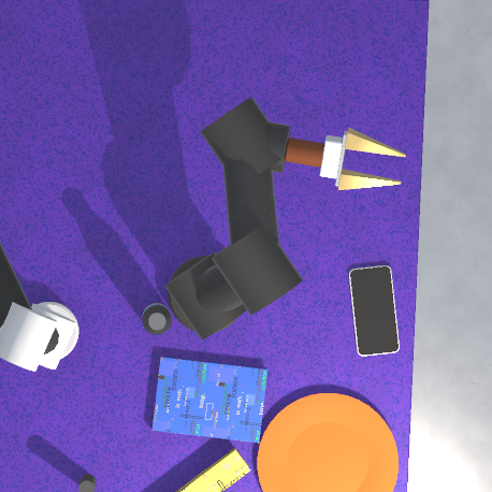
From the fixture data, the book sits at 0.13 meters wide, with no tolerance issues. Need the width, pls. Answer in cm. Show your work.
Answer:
Real span = 13.0 cm (from the question)
There's nothing to calculate: the width is 13.0 cm.
